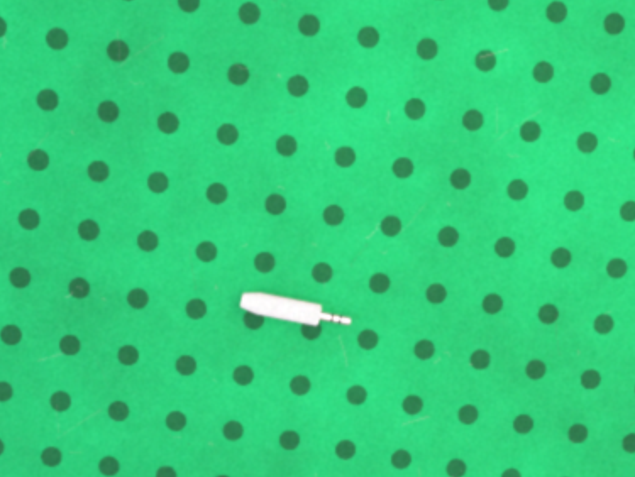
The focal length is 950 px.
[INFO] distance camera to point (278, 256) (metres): 0.406
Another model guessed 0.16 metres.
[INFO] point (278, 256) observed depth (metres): 0.406
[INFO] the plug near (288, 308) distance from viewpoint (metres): 0.399
